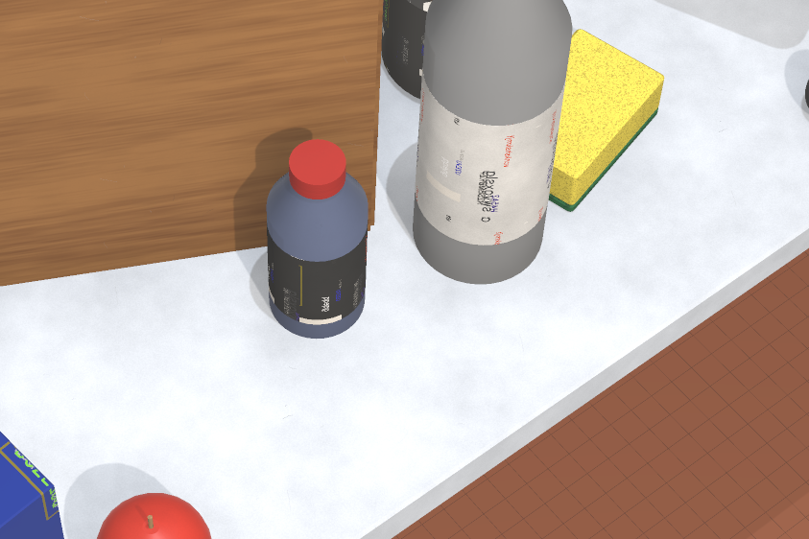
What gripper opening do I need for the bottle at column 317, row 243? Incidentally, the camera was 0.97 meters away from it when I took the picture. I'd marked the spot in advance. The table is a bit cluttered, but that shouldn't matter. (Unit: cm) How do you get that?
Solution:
Distance from the camera = 97.0 cm (as stated)
Opposite edges: (267, 238), (367, 238)
Size in pixels = 367 - 267 = 100 px
Focal length ≈ 2290 px
Real size = distance from the camera × size in pixels / focal length = 97.0 × 100 / 2290 = 4.2 cm
